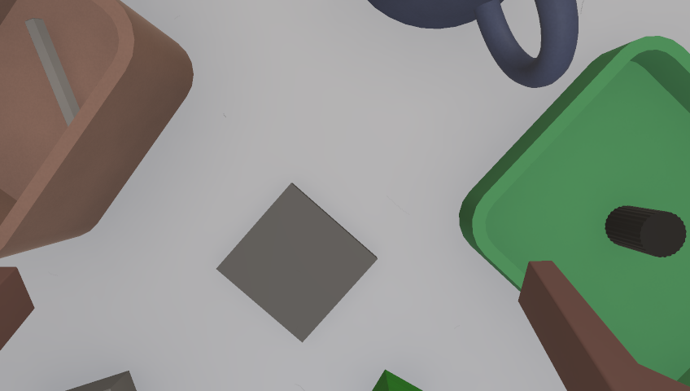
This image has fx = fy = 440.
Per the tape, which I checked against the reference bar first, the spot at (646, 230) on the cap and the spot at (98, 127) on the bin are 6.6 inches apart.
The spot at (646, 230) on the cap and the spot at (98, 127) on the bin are 6.6 inches apart.
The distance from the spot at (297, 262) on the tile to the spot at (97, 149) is 2.9 inches.
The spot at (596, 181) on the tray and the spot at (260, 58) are 5.1 inches apart.
